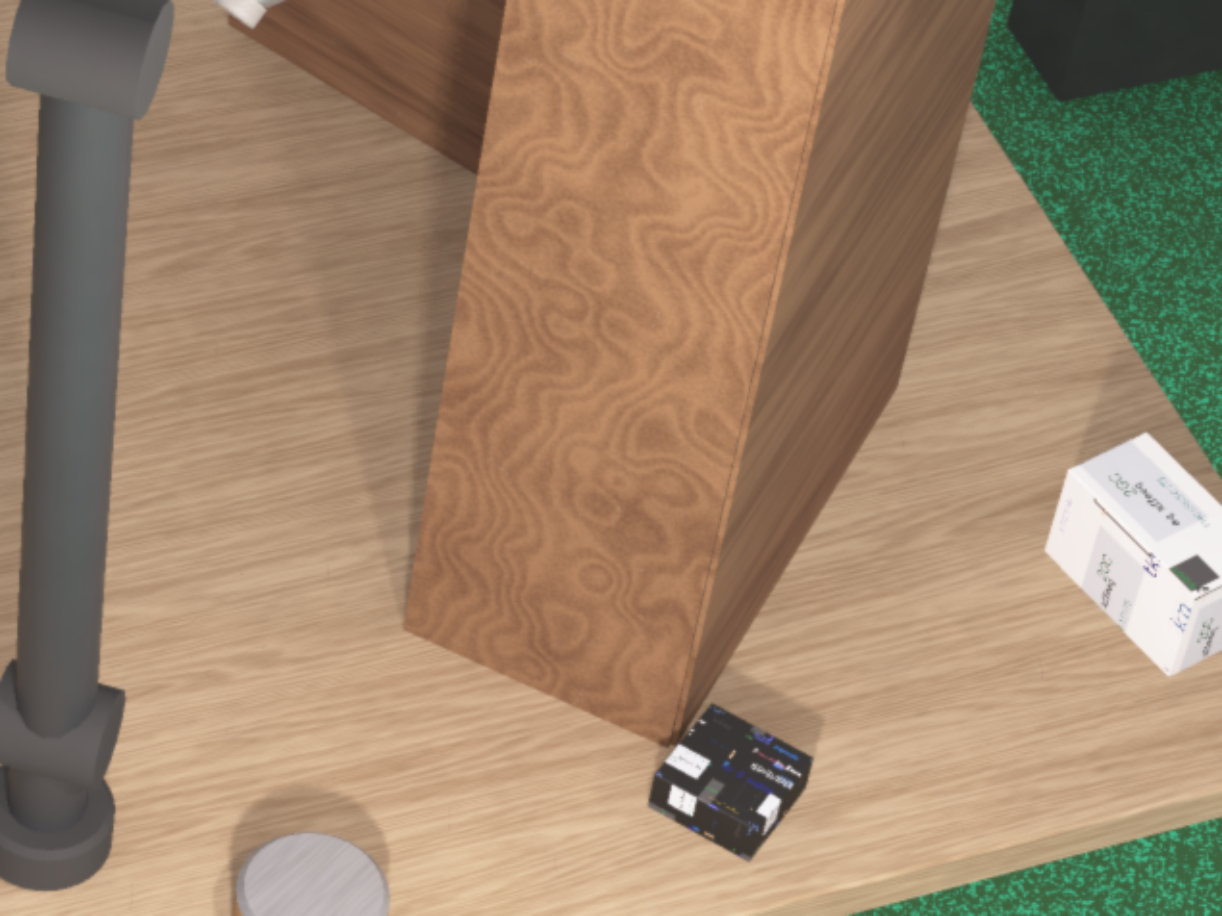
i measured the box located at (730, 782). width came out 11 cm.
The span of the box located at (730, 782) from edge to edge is 11 cm.
